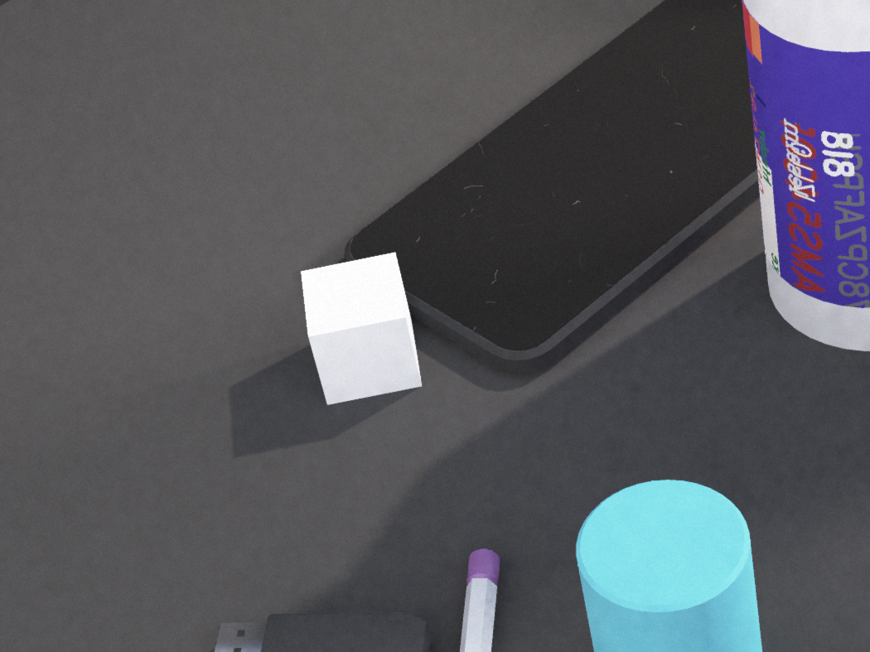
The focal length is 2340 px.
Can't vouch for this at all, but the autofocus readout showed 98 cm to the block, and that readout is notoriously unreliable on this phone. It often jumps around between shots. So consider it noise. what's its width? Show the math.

Distance from the camera ≈ 58.7 cm
Edge pixels: (309, 339), (410, 318)
Apparent span = √((410 - 309)² + (339 - 318)²) = 103 px
Actual span = distance from the camera · apparent span / focal length = 58.7 · 103 / 2340 = 2.6 cm
